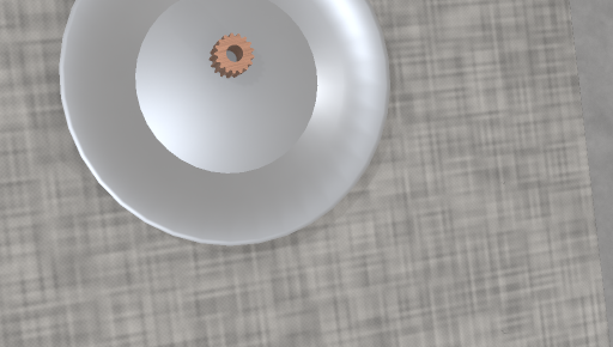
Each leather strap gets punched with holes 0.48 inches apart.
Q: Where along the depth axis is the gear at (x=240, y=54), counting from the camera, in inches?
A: 16
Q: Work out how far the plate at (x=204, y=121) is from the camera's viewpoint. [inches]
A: 16
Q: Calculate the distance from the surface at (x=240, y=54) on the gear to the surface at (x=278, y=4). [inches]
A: 2
